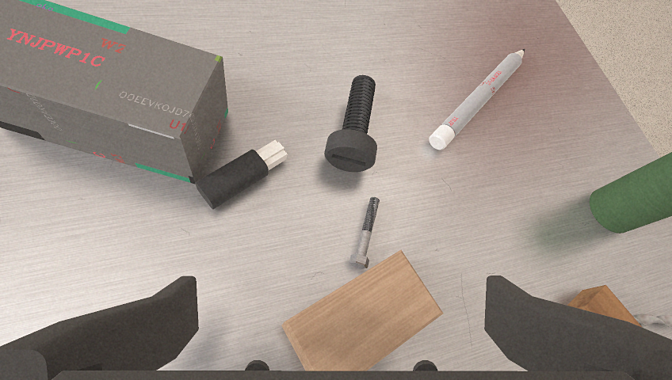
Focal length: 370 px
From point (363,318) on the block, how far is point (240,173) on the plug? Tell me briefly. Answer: Looks like 9.9 centimeters.
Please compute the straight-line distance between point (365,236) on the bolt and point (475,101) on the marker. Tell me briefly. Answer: About 13.2 centimeters apart.
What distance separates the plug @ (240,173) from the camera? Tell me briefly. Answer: Roughly 20.3 centimeters.
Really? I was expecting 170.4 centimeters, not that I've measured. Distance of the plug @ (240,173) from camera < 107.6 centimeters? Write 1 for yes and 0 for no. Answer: 1
